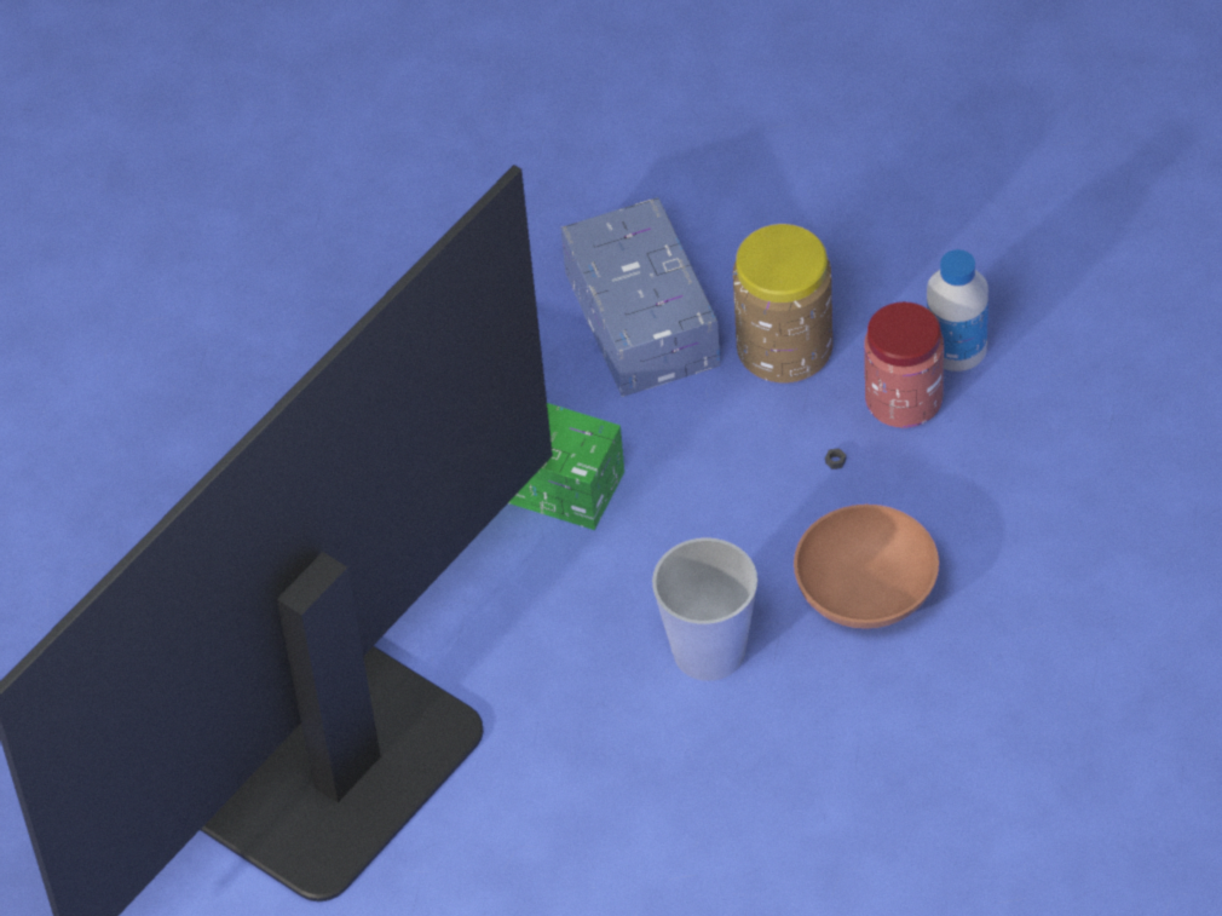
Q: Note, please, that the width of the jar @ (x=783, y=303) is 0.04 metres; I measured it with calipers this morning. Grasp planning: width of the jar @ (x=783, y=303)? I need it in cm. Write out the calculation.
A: Real size = 4.0 cm (your figure)
There's nothing to calculate: the width is 4.0 cm.
